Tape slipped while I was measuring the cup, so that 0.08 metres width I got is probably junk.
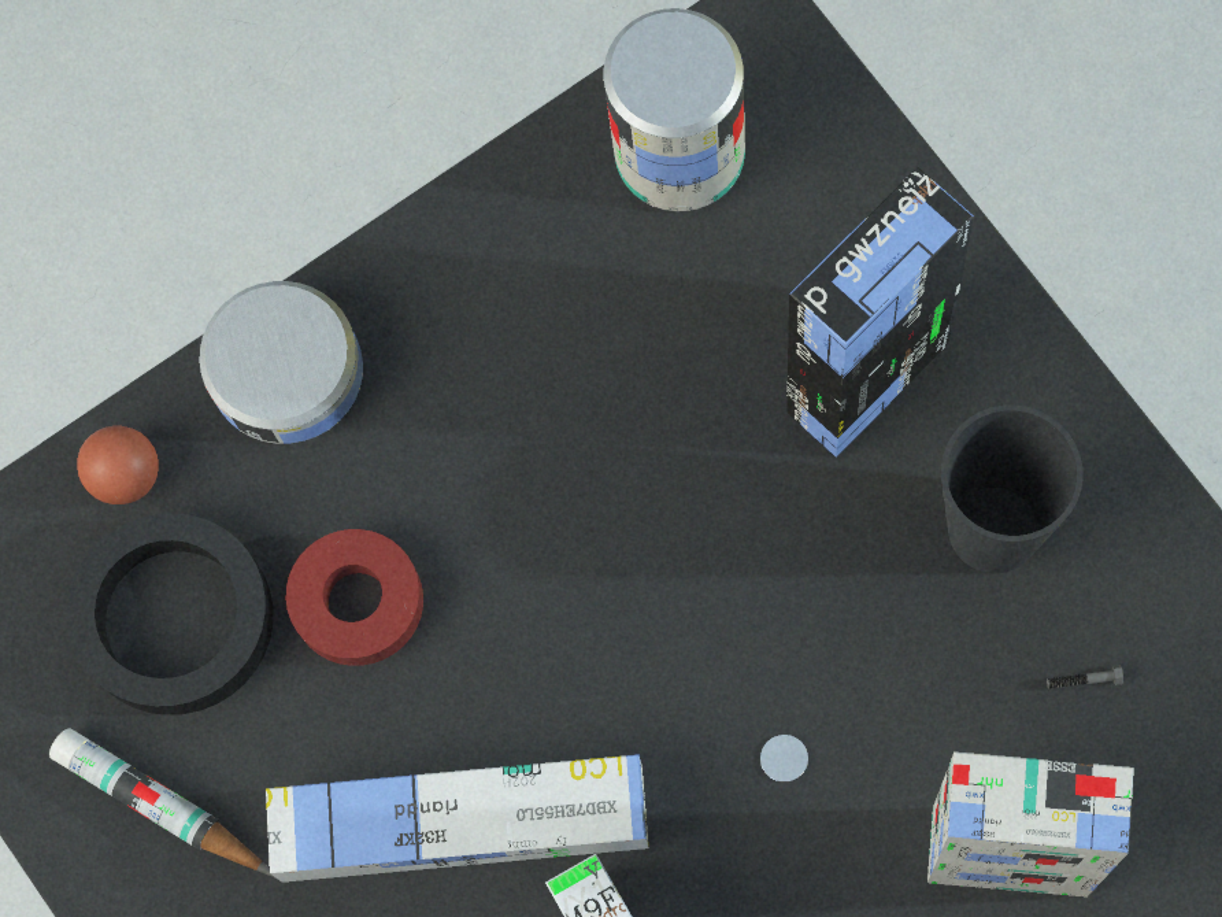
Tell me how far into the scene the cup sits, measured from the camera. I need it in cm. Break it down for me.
Actual size ≈ 8.3 cm
Opposite edges: (949, 537), (1060, 425)
Apparent size = √((1060 − 949)² + (537 − 425)²) = 158 px
Focal length ≈ 2620 px
Distance from the camera = focal length × actual size ÷ apparent size = 2620 × 8.3 ÷ 158 = 137.6 cm
